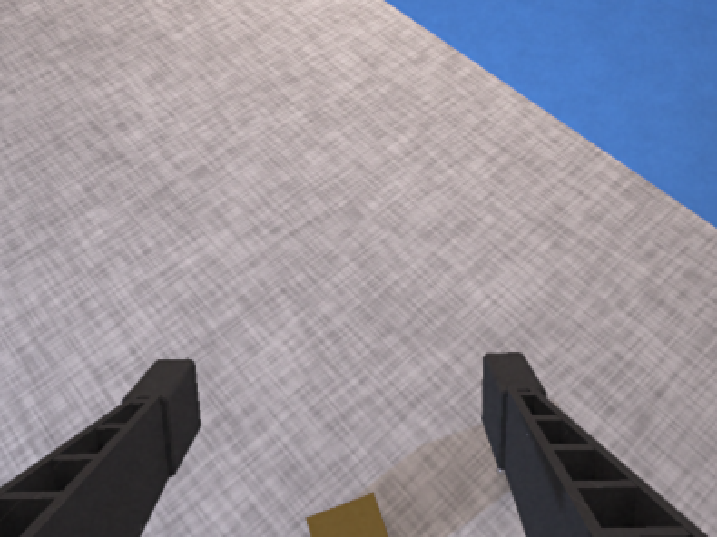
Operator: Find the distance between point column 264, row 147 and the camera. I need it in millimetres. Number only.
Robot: 513
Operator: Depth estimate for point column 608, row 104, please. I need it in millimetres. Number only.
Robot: 1353
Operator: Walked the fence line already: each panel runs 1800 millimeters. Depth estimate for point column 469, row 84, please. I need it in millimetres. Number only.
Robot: 540
